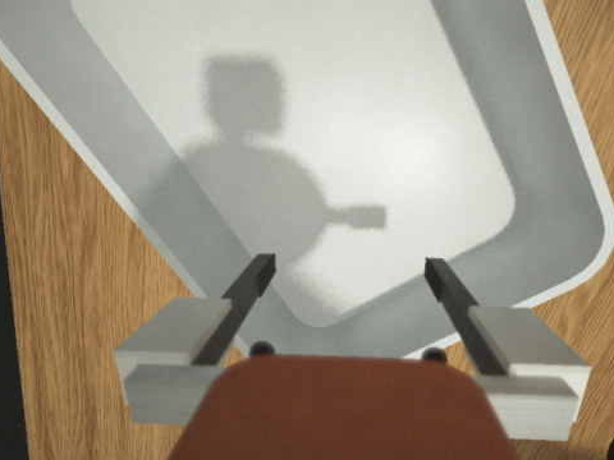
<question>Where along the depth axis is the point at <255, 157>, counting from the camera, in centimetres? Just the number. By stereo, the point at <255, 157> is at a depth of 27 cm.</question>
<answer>27</answer>
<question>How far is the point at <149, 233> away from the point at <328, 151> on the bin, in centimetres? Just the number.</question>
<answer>14.7</answer>
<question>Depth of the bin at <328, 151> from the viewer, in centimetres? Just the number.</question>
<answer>26</answer>
